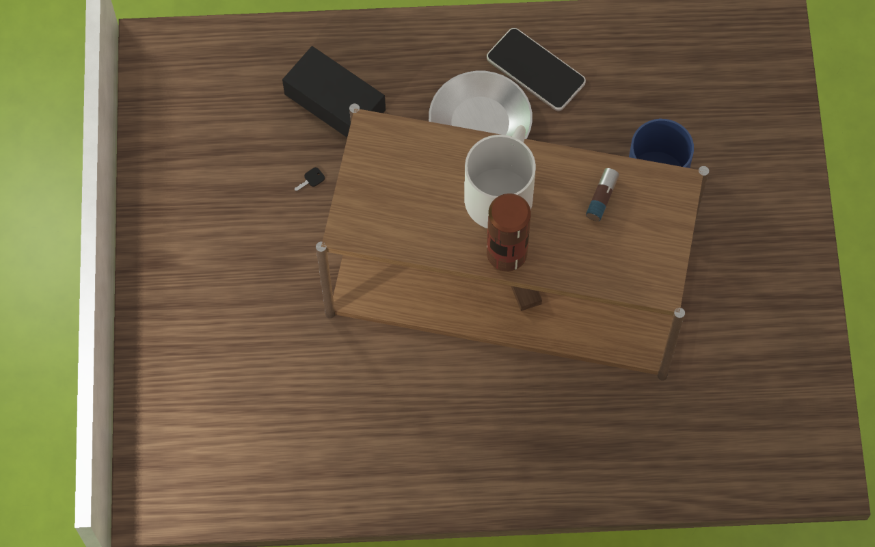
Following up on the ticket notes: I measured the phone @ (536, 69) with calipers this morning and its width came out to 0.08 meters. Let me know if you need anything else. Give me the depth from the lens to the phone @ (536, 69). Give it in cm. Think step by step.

Real size = 8.0 cm, as given
Edges: (523, 87), (548, 51)
Apparent size = sqrt((548 - 523)^2 + (87 - 51)^2) = 44 px
Focal length ≈ 2150 px
Depth = focal length * real size / apparent size = 2150 * 8.0 / 44 = 390.9 cm
